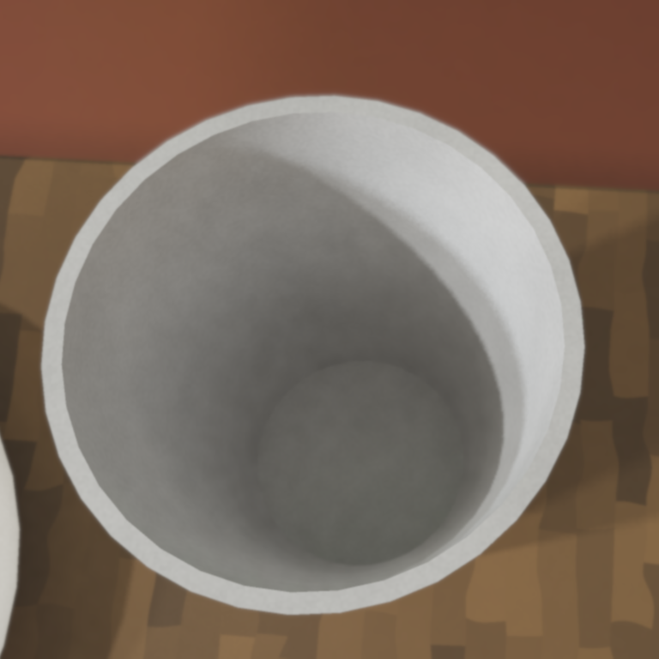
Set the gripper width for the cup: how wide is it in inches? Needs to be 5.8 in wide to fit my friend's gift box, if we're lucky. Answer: 3.2 in
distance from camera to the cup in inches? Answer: 10 in
